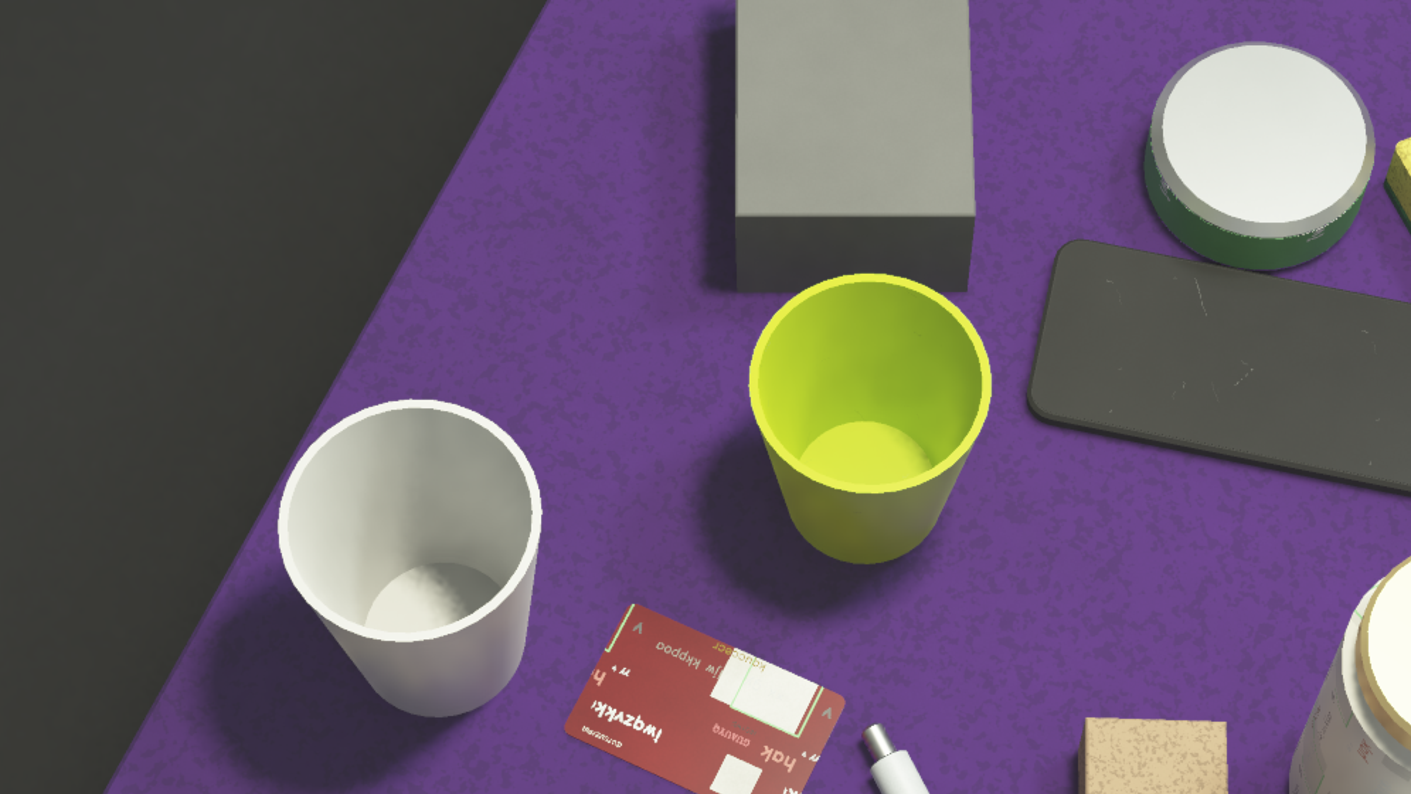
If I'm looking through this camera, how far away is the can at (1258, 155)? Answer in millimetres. about 1224mm
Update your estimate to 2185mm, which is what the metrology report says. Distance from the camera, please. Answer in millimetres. 2185mm
